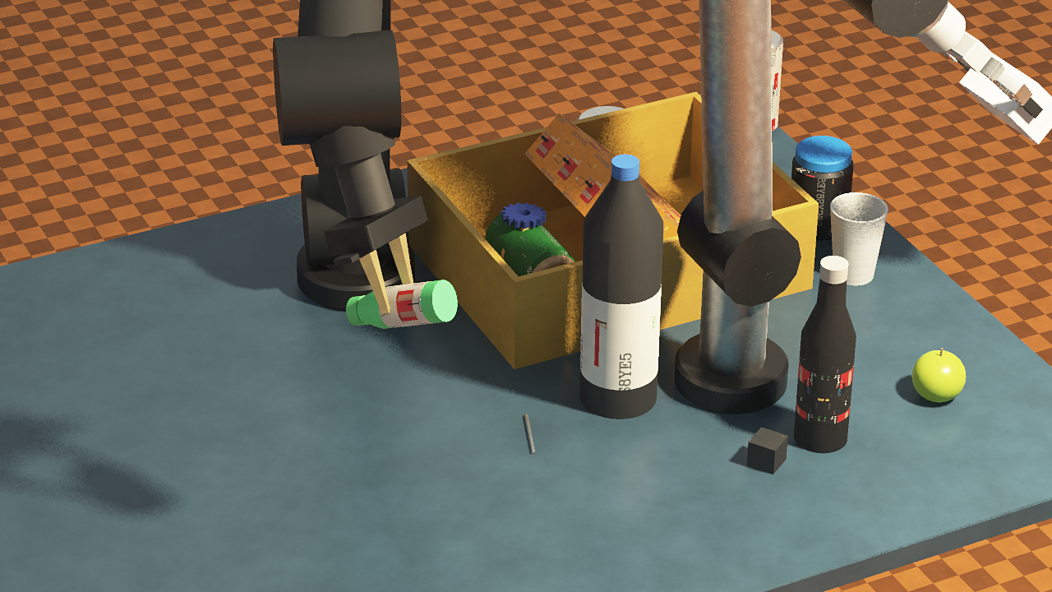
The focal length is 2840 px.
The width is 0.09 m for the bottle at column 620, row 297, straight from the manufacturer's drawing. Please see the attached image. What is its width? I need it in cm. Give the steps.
Actual size ~ 9.0 cm (as stated)
So the width is 9.0 cm.
